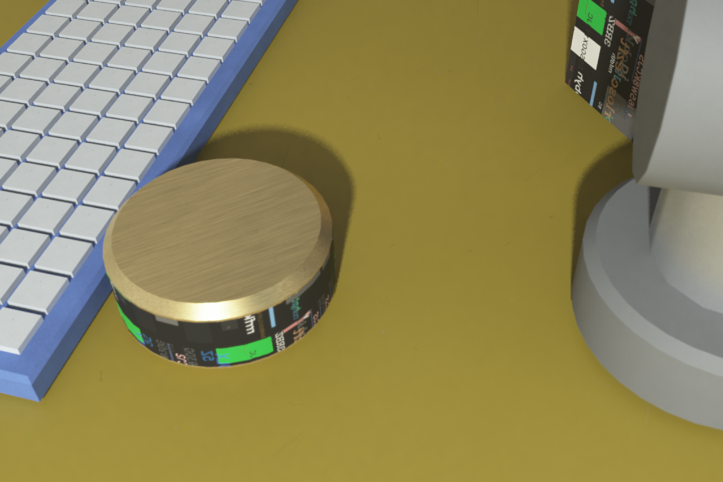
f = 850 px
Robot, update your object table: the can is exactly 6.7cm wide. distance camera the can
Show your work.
True size ~ 6.7 cm (as stated)
Edge pixels: (112, 290), (333, 235)
Size in pixels = sqrt((333 - 112)**2 + (290 - 235)**2) = 228 px
Distance = focal length * true size / size in pixels = 850 * 6.7 / 228 = 25.0 cm
